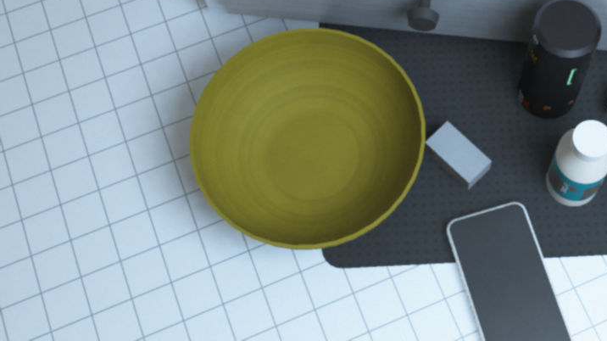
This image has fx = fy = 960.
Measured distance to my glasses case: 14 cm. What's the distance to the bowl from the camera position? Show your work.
Real size ≈ 19.4 cm
Edge pixels: (189, 138), (425, 138)
Size in pixels = 425 - 189 = 236 px
Distance from the camera = focal length × real size / size in pixels = 960 × 19.4 / 236 = 78.9 cm
